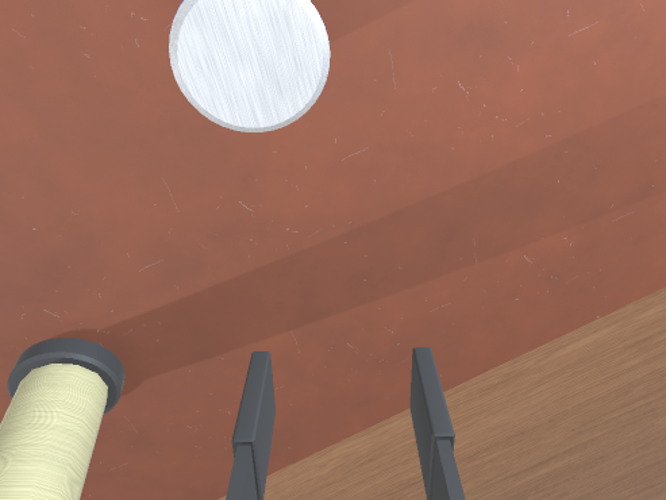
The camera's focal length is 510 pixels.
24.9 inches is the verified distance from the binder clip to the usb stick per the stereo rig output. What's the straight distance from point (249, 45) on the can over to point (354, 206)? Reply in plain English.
7.9 inches or so.
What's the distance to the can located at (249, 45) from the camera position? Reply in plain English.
Looks like 8.9 inches.
